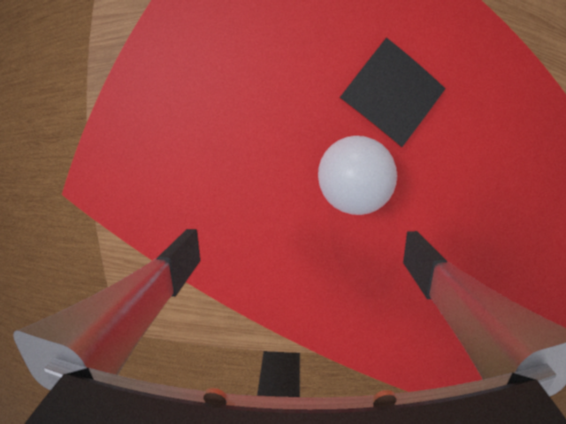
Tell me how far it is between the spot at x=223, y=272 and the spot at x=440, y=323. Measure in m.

0.23 metres.

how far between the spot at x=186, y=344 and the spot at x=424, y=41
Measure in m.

1.554 metres.

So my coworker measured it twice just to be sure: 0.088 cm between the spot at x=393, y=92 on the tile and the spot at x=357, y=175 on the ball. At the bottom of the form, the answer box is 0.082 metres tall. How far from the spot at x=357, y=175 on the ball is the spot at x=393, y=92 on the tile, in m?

0.088 cm can't be right. It looks like about 0.088 metres.

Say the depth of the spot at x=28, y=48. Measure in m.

1.024 metres.

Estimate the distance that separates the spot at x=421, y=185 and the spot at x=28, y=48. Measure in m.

1.743 metres.

